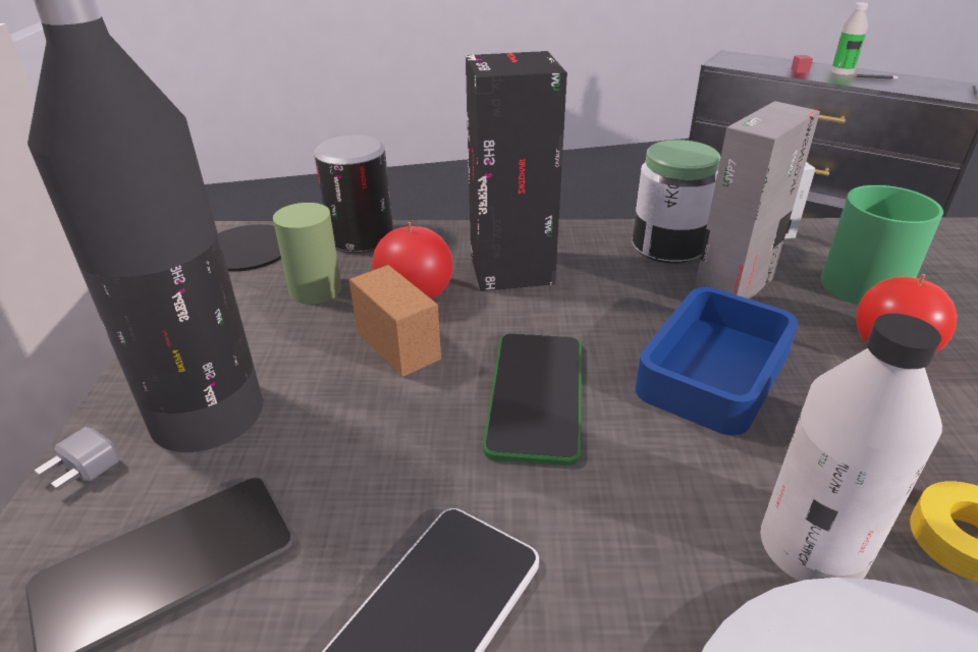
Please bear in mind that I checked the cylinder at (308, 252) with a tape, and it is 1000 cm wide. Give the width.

That 1000 cm doesn't fit this picture. I'd estimate 5.1 cm.

